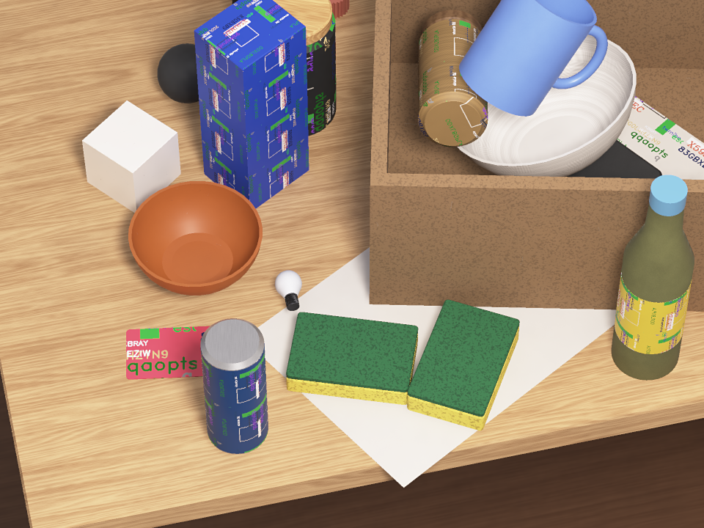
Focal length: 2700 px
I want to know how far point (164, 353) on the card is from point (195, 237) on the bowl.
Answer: 0.13 m
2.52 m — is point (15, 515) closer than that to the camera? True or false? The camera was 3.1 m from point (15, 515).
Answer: false
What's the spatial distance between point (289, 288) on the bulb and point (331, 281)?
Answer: 0.05 m
